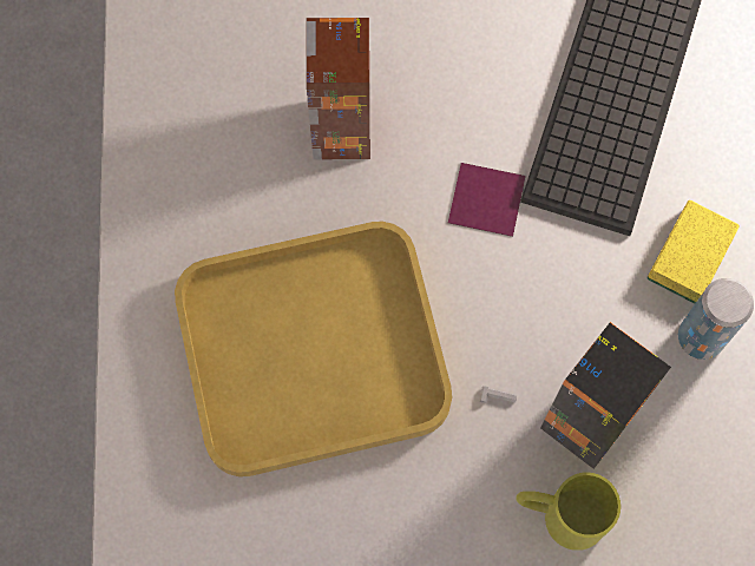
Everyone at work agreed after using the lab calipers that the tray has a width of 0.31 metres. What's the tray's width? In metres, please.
0.31 metres.
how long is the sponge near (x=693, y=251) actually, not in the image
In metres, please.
Roughly 0.12 metres.
